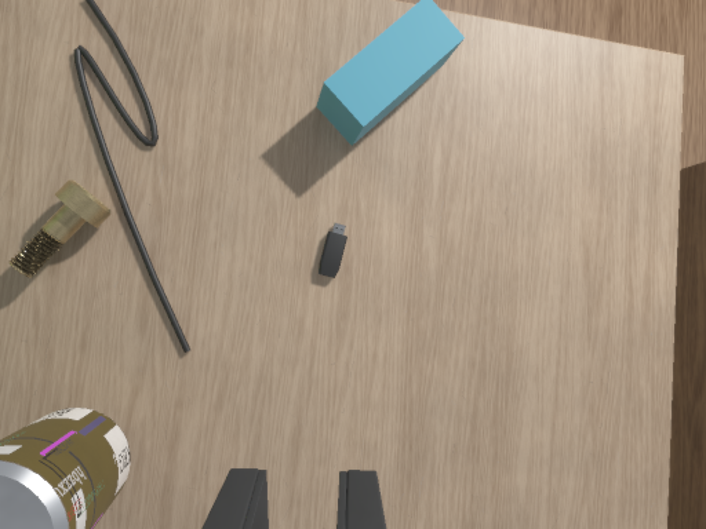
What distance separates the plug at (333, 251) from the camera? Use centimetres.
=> 36.4
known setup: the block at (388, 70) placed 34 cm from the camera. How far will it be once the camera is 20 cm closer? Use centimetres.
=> 14
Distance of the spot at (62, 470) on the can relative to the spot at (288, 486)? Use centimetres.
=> 15.1
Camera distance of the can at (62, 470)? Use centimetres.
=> 23.9
